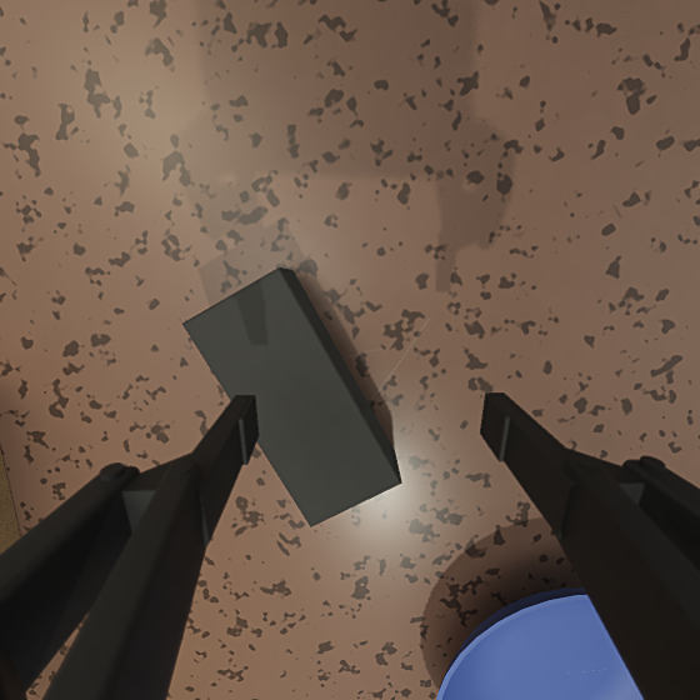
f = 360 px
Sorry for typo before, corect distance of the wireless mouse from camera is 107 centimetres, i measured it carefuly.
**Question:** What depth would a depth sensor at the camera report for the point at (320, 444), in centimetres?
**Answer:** 16.6 centimetres.

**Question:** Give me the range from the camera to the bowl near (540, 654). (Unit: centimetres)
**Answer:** 22.2 centimetres.

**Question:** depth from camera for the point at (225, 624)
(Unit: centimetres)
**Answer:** 22.7 centimetres.

